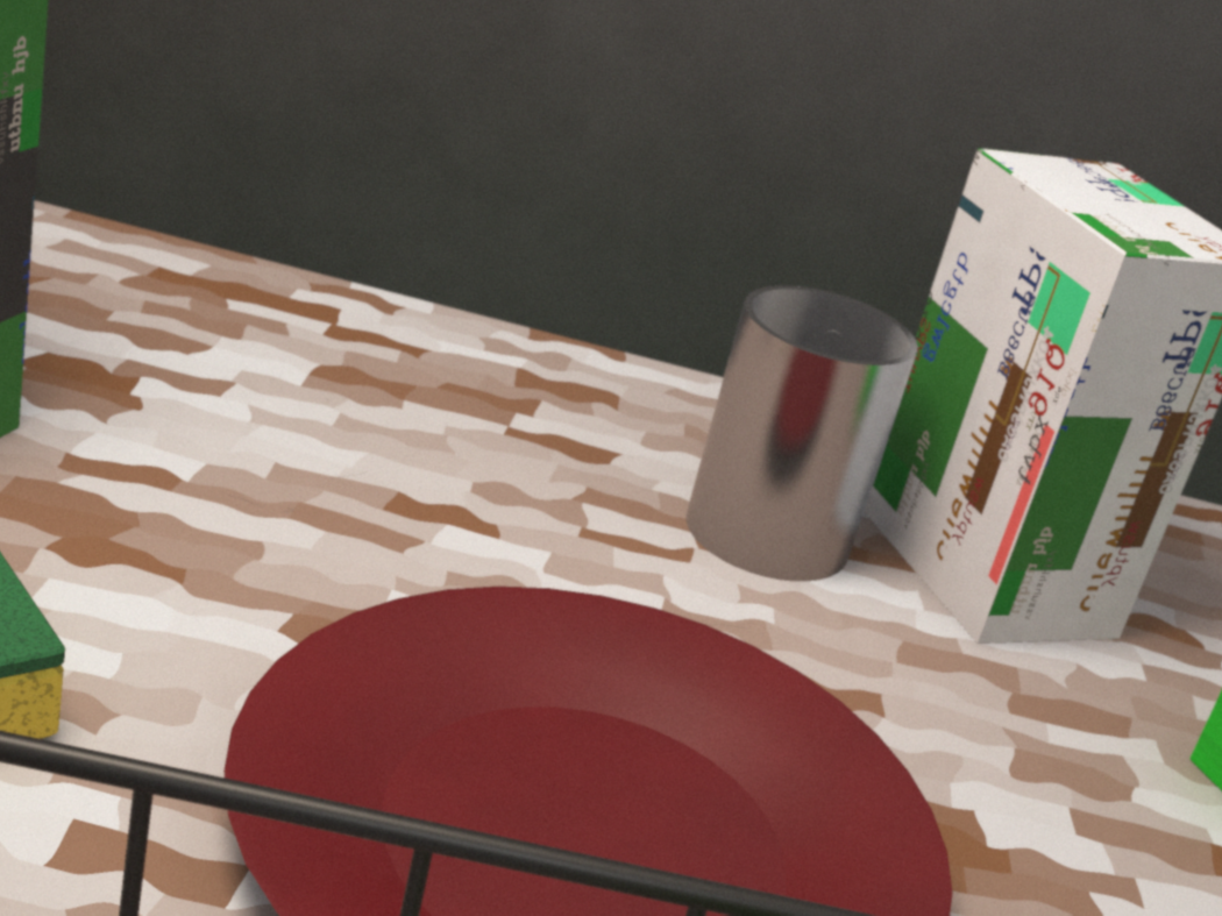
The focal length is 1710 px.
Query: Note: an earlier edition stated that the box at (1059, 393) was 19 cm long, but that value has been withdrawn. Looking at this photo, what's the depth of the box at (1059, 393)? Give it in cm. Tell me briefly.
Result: The range from the camera to the box at (1059, 393) is 60 cm.
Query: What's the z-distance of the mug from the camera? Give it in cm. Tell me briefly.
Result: Along the camera's viewing axis, the mug is 62.3 cm out.
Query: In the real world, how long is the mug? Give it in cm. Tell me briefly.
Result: Along its longest axis, the mug measures 11.4 cm.
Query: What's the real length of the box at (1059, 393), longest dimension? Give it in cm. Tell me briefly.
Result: Along its longest axis, the box at (1059, 393) measures 18 cm.
